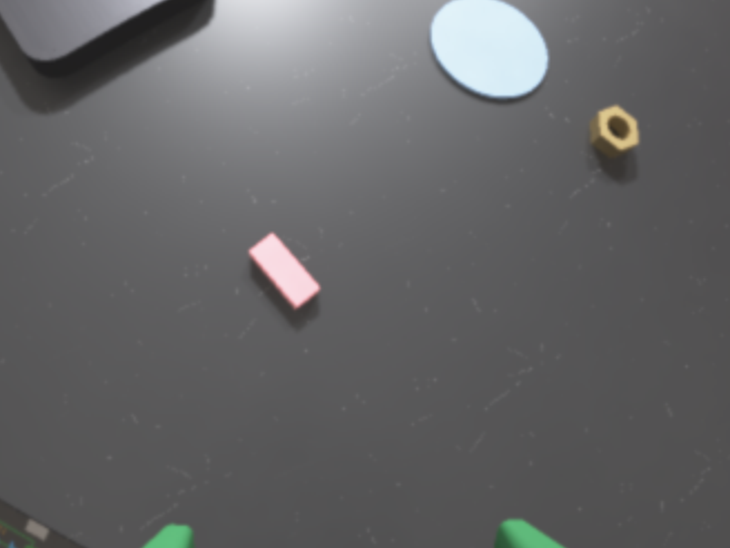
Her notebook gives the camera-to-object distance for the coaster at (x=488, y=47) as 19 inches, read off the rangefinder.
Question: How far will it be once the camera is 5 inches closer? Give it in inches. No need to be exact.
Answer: 14 inches

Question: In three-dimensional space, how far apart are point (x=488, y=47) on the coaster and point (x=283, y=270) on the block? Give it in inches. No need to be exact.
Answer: 9 inches

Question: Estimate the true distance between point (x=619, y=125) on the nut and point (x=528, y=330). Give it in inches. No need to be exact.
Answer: 7 inches

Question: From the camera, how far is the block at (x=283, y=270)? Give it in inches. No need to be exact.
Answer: 16 inches

